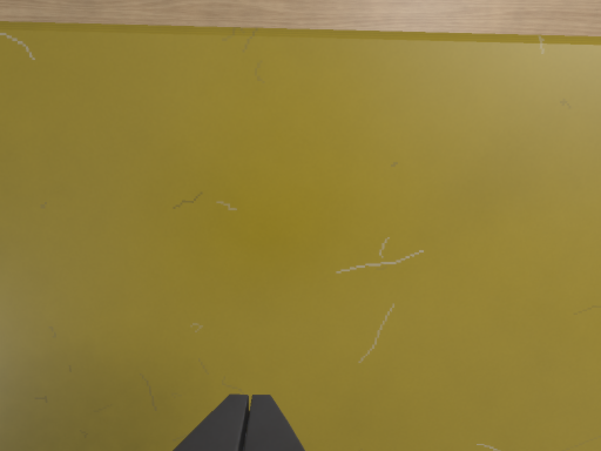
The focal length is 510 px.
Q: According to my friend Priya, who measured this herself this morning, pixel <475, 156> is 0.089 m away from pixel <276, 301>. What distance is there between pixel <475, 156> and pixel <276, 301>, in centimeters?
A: 8.9
